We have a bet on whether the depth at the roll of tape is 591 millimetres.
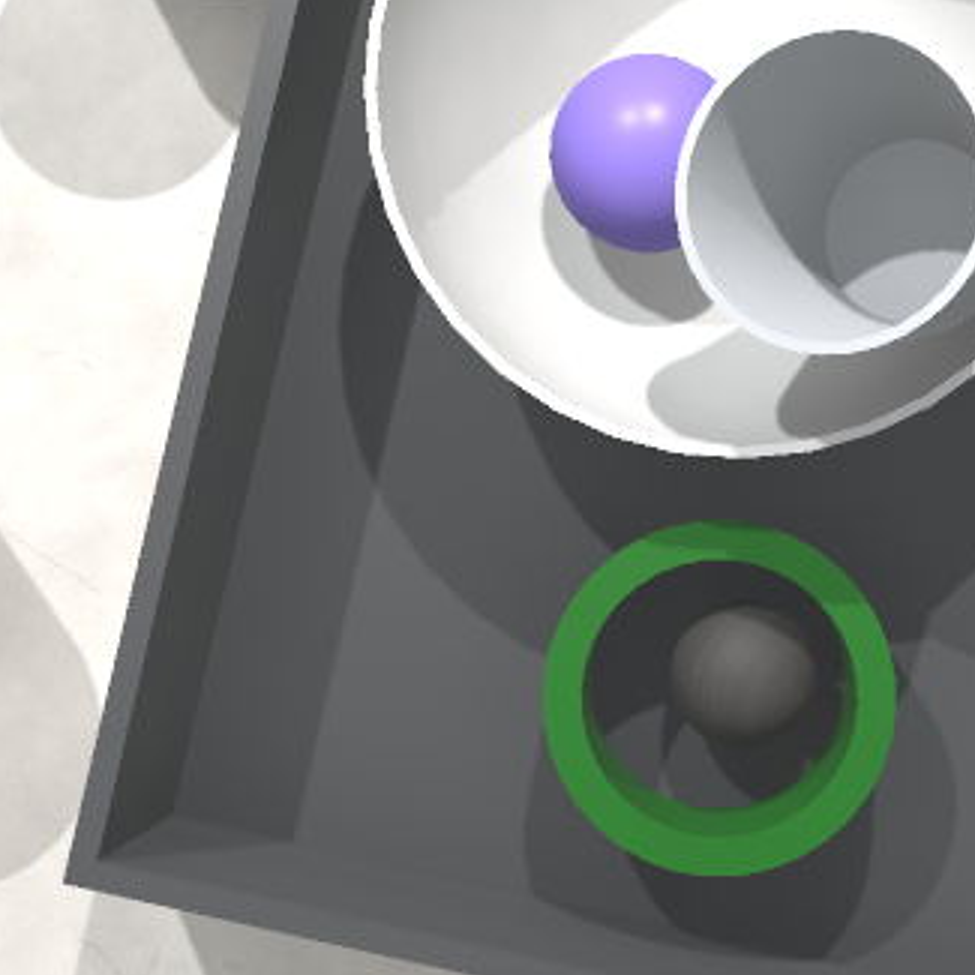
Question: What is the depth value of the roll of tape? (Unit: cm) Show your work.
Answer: Real size ~ 9.6 cm
Opposite edges: (544, 697), (895, 697)
Size in the image = 895 - 544 = 351 px
Focal length ~ 1910 px
Distance = focal length * real size / size in the image = 1910 * 9.6 / 351 = 52.2 cm
